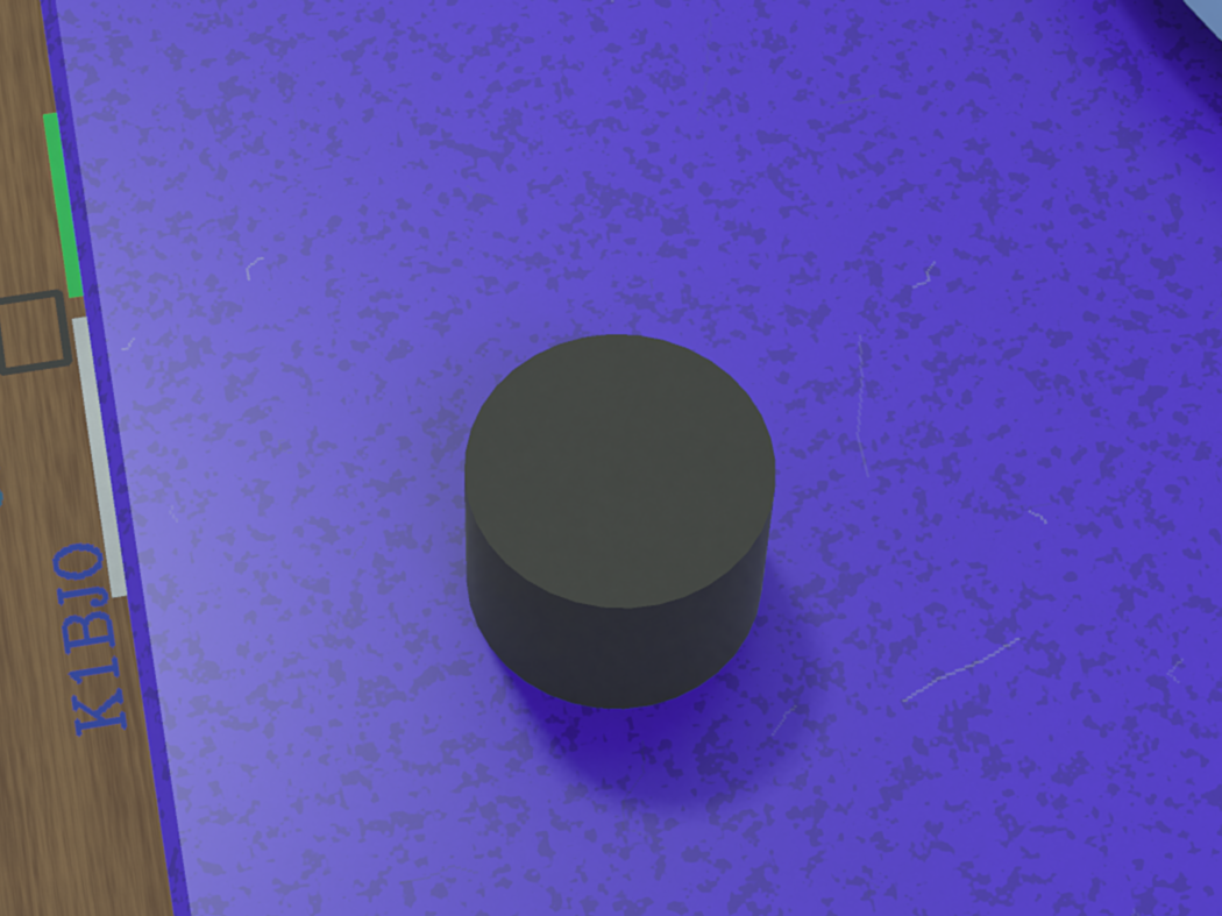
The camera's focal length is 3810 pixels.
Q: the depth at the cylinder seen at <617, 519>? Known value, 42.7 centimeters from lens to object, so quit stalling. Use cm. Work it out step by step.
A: Distance ~ 42.7 cm (as stated)
Answer: 42.7 cm
